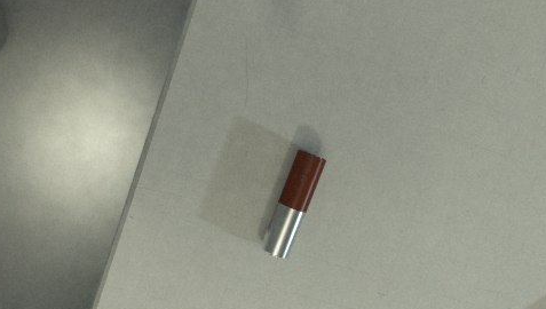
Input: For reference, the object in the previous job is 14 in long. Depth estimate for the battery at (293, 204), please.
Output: Approx. 10.6 in.
